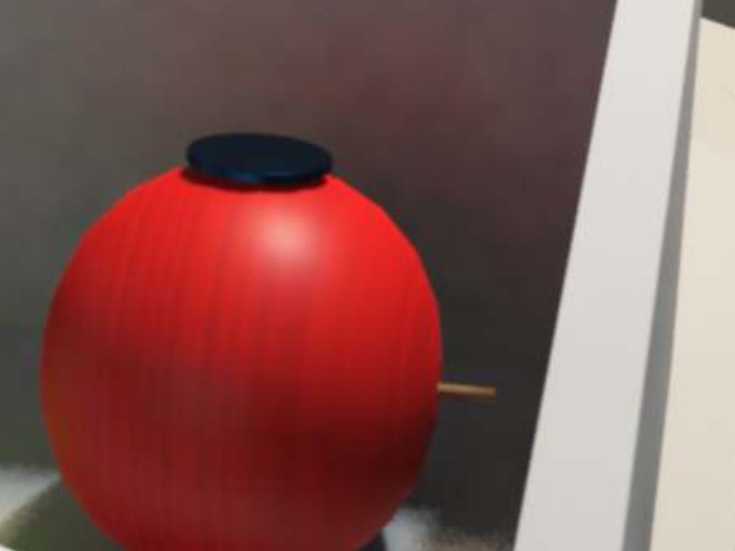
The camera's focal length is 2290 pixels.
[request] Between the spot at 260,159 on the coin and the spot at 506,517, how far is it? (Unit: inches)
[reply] It's about 3.5 inches.
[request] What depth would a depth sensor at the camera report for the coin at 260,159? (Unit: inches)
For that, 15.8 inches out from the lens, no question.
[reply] You said it's 15.8 inches.
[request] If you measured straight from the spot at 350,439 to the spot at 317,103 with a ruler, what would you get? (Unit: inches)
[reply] Straight line: 3.6 inches.
